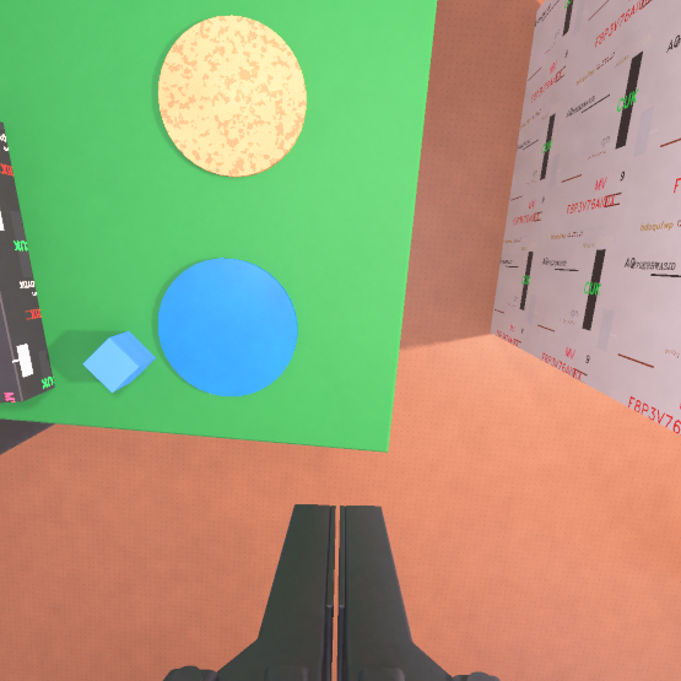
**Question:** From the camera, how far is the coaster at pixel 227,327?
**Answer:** 0.326 meters

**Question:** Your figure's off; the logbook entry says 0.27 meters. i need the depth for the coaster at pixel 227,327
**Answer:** 0.27 meters

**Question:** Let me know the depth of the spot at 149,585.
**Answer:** 1.065 meters

